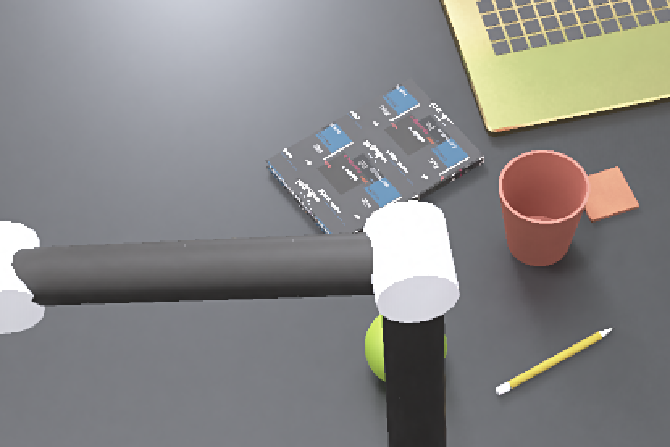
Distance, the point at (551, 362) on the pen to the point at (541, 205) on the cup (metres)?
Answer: About 0.17 m.
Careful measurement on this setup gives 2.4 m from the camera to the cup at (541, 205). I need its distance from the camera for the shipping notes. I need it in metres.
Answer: 2.4 m.
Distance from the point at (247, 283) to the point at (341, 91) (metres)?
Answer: About 0.77 m.
